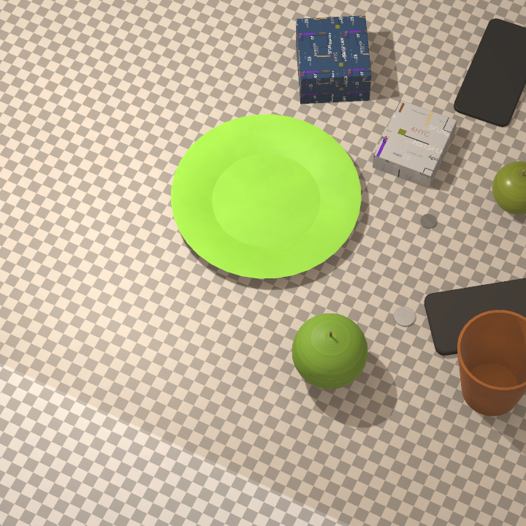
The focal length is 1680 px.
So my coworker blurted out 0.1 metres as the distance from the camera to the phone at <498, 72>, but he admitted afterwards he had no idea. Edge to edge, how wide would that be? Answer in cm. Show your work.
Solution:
Depth: about 201.6 cm
Edge pixels: (472, 61), (525, 83)
Size in pixels = sqrt((525 - 472)^2 + (83 - 61)^2) = 57 px
True size = depth * size in pixels / focal length = 201.6 * 57 / 1680 = 6.8 cm
